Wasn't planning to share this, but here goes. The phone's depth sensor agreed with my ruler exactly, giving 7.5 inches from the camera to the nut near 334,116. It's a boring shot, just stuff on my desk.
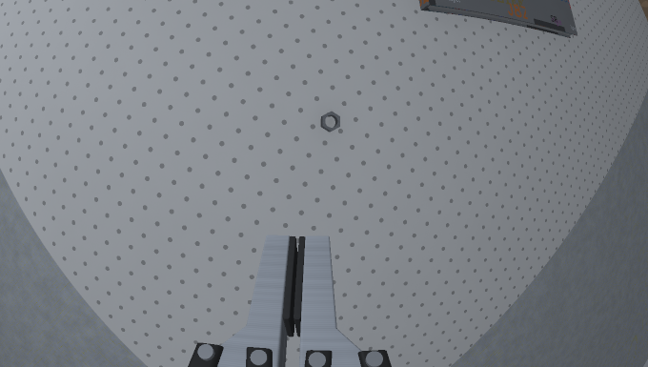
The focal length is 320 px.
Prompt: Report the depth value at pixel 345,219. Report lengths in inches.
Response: Depth: 7.9 inches.

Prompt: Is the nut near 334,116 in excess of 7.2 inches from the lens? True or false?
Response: true

